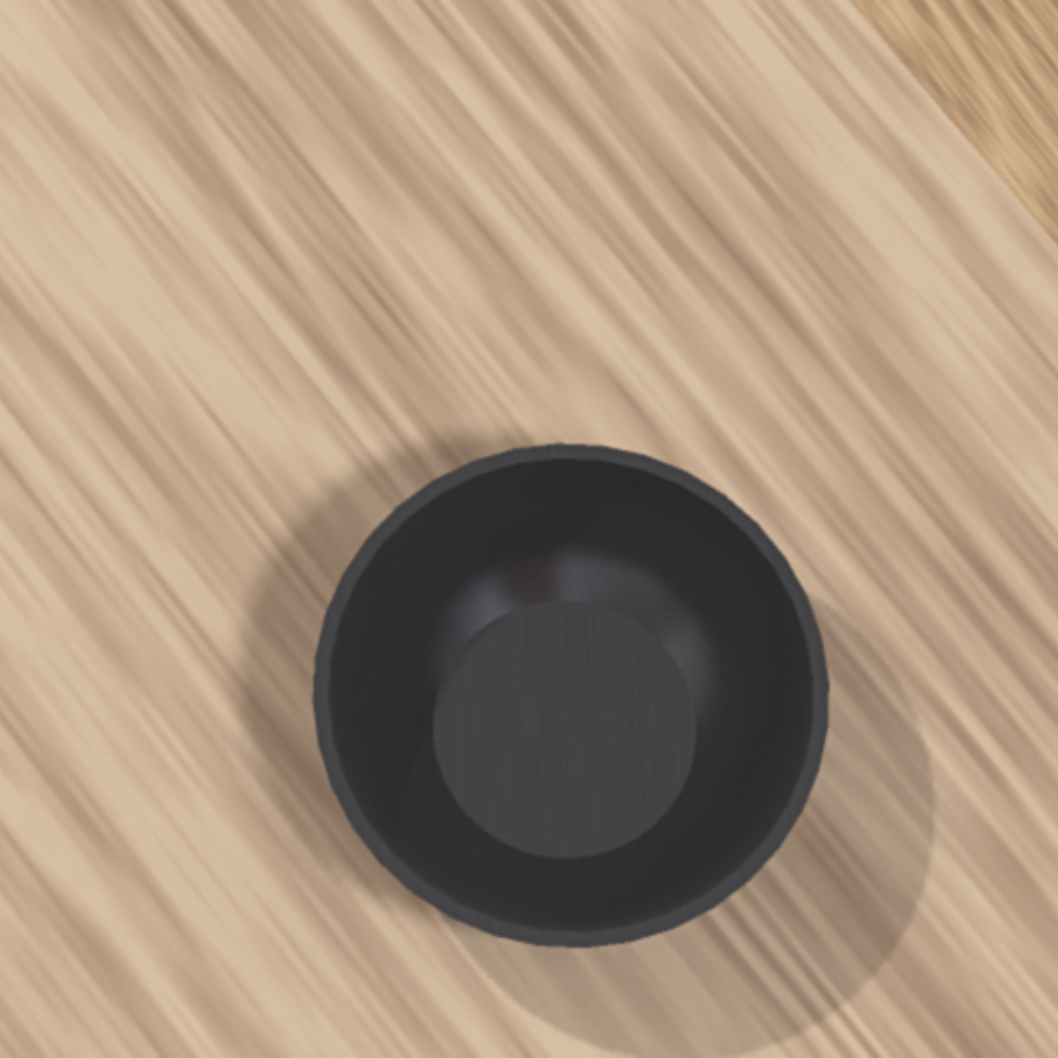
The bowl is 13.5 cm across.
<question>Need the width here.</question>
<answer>13.5 cm</answer>
